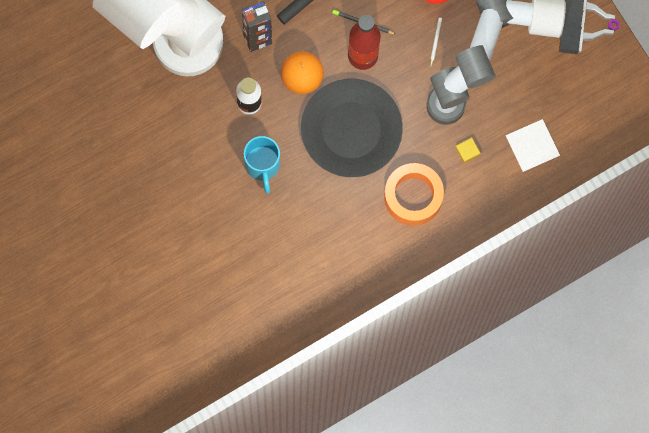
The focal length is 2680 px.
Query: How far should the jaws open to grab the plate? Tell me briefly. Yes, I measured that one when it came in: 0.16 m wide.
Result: It's 0.16 m, as stated.
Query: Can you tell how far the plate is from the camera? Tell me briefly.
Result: Depth: 4.24 m.
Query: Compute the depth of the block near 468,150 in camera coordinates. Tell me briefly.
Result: That's 4.22 m.
